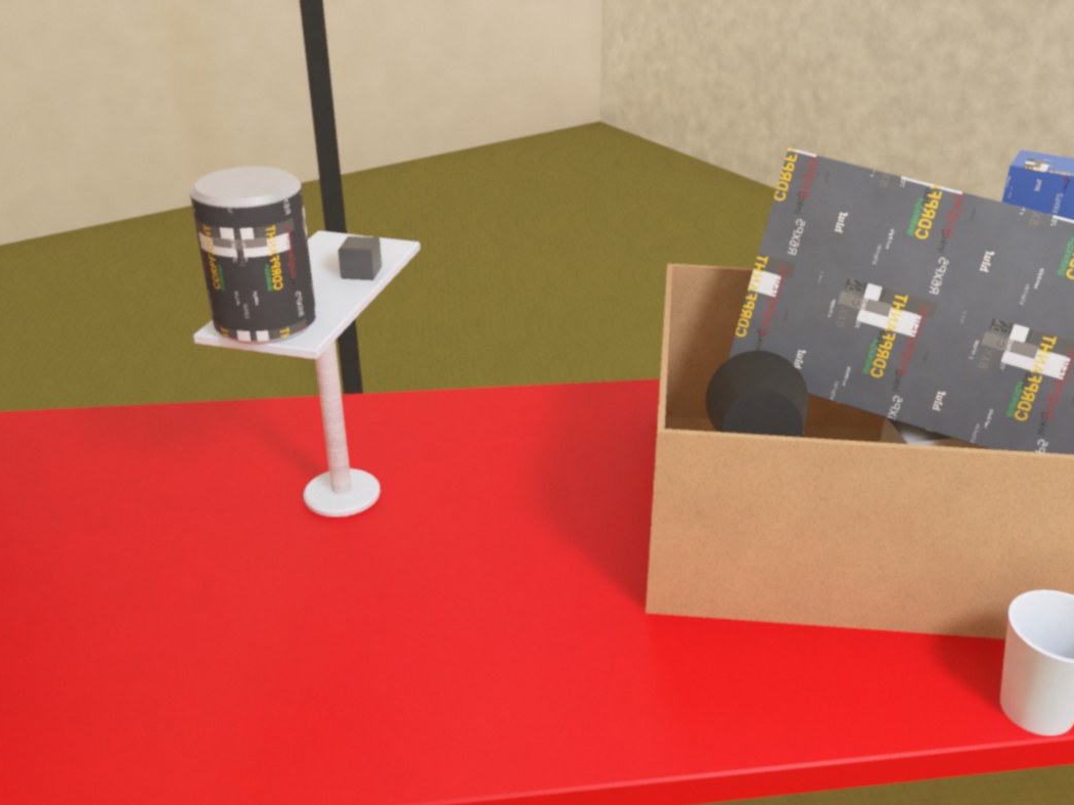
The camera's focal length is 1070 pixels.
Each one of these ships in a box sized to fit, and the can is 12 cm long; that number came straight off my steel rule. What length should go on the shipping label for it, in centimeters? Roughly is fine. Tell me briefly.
It's 12 cm.
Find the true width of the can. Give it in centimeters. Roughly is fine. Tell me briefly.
7 cm
